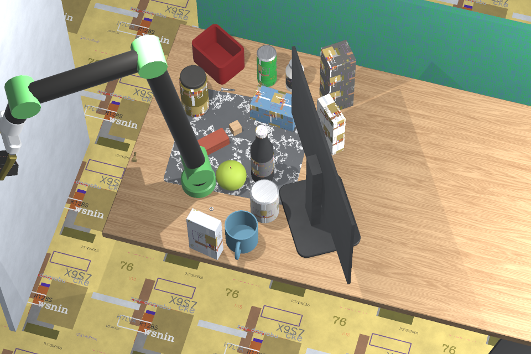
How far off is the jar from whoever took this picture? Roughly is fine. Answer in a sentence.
The camera is 4.5 m from the jar.

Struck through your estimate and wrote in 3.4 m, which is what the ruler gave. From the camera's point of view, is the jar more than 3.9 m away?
No.

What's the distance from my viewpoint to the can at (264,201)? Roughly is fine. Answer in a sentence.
The camera is 3.3 m from the can at (264,201).

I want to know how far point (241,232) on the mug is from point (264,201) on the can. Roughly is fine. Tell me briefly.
0.1 m

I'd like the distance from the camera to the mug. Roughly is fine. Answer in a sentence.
It's 3.4 m away.

